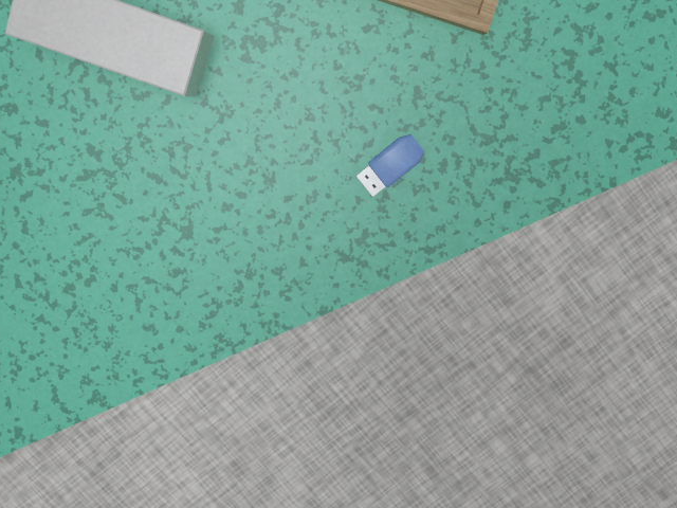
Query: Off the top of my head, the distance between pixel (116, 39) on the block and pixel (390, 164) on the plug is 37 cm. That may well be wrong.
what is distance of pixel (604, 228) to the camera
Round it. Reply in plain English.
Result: Relative to the camera, pixel (604, 228) sits at a depth of 39 cm.
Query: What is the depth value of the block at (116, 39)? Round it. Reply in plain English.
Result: The z-distance from the camera to the block at (116, 39) is 34 cm.
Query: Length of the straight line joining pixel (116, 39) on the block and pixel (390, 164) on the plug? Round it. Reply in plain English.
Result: A string stretched from pixel (116, 39) on the block to pixel (390, 164) on the plug would measure 15 cm.
